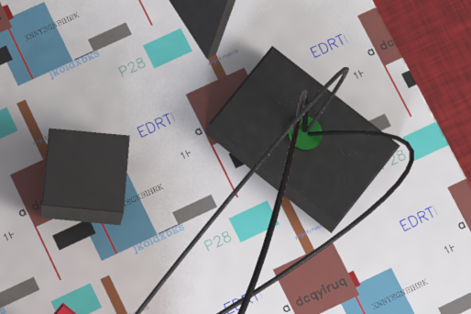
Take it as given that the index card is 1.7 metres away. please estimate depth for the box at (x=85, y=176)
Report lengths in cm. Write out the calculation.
Real span ~ 6.2 cm
Edge pixels: (45, 173), (126, 180)
Span in the image = sqrt((126 - 45)**2 + (180 - 173)**2) = 81 px
Focal length ~ 2320 px
Depth = focal length * real span / span in the image = 2320 * 6.2 / 81 = 177.6 cm
